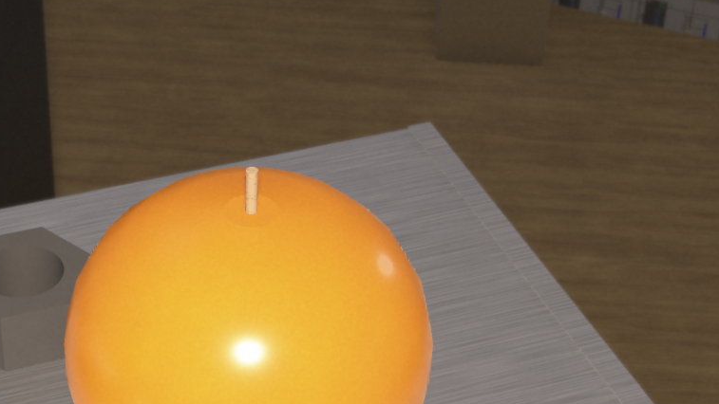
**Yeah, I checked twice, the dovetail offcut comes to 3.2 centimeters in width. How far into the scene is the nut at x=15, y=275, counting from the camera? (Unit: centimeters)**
46

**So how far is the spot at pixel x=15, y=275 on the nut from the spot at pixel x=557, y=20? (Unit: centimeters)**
293.4

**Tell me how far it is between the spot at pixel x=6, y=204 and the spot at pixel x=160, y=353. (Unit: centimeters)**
156.7

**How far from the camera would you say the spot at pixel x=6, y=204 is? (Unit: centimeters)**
189.4

